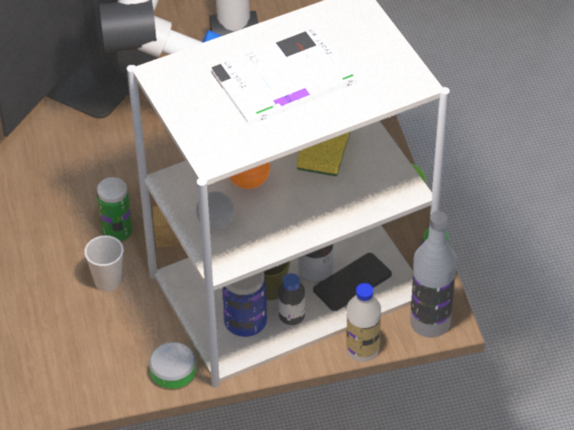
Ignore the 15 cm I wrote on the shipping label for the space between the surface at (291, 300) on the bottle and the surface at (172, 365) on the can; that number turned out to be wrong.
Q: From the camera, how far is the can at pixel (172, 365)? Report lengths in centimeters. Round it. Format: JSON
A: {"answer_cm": 332}
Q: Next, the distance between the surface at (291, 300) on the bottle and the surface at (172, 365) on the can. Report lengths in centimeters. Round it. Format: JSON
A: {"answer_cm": 25}
